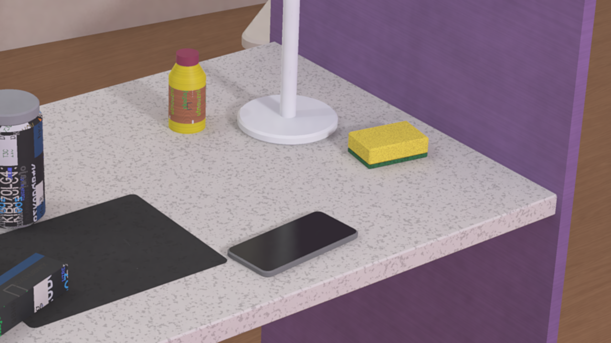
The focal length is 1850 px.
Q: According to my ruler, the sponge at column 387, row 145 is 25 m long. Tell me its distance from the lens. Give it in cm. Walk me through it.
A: 25 m can't be right, so I'll go by the picture.
Real size ≈ 10.3 cm
Opposite edges: (349, 152), (427, 136)
Size in pixels = √((427 - 349)² + (152 - 136)²) = 80 px
Depth = focal length × real size / size in pixels = 1850 × 10.3 / 80 = 238.2 cm
